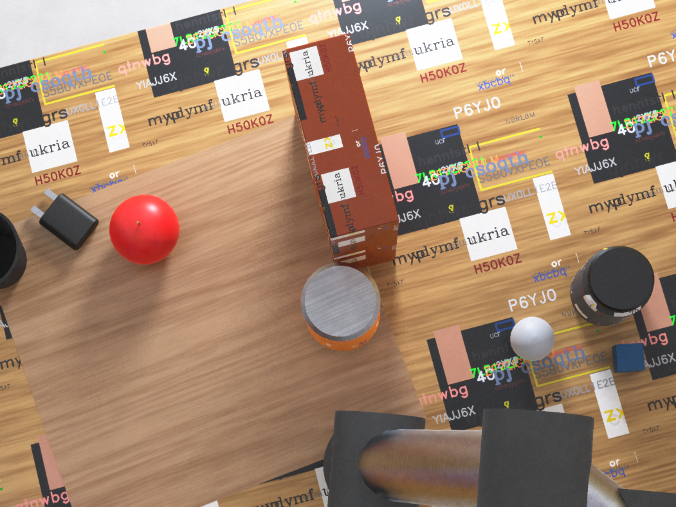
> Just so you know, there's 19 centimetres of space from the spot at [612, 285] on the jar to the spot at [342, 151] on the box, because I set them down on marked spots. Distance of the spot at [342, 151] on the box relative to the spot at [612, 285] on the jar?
19 centimetres
